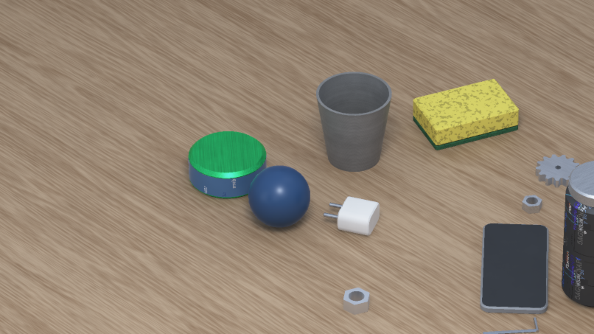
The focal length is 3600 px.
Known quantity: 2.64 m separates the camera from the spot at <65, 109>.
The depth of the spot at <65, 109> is 2.64 m.
